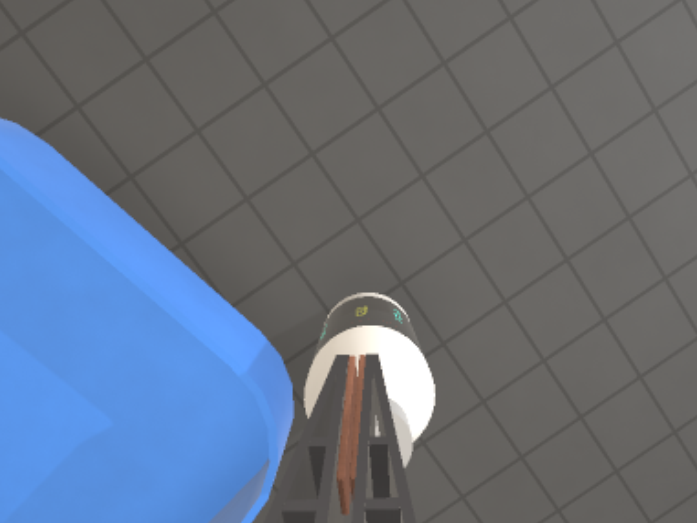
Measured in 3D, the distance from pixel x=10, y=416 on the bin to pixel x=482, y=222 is 33 centimeters.
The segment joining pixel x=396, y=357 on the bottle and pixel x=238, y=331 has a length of 12.9 centimeters.
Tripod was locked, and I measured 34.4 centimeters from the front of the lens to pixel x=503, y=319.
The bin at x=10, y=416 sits 35.8 centimeters from the camera.
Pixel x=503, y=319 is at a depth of 34.4 centimeters.
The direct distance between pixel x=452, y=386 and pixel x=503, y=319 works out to 5.8 centimeters.
